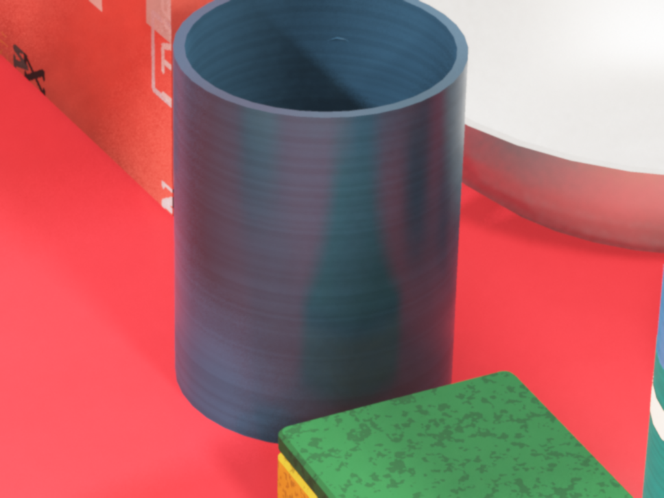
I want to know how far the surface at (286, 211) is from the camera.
roughly 0.774 m

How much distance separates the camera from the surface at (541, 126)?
roughly 0.956 m

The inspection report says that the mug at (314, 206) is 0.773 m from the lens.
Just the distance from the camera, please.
0.773 m

